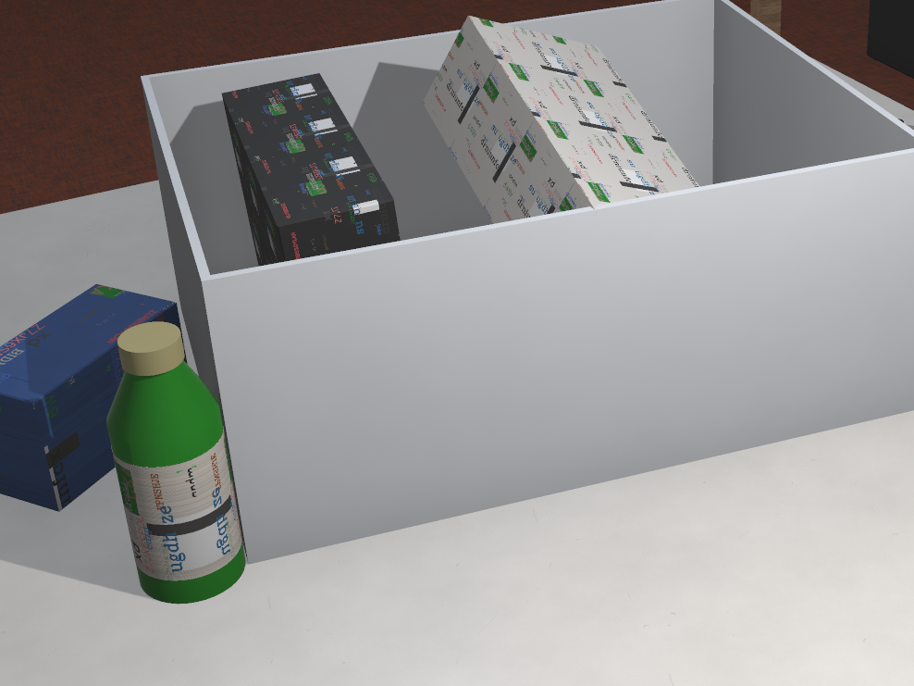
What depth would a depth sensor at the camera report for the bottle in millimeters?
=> Approximately 771mm
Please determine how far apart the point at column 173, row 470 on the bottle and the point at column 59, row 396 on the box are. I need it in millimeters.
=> Approximately 131mm
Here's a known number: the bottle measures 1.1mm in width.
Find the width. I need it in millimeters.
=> It looks closer to 54mm, so I'd double-check that 1.1mm.
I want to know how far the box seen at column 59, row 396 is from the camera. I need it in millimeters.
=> Approximately 865mm
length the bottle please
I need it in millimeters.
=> Approximately 148mm
